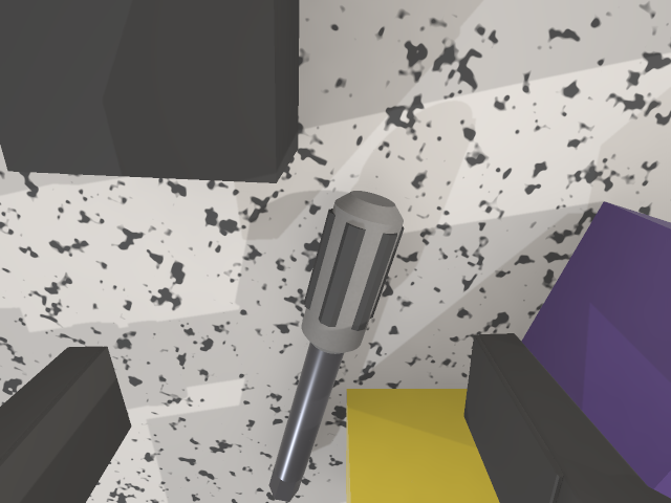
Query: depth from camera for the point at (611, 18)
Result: 81 millimetres
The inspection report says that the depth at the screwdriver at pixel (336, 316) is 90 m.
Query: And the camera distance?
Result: About 90 millimetres, going by the photo. Is 90 m a typo?
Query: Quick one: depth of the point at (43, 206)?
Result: 97 millimetres
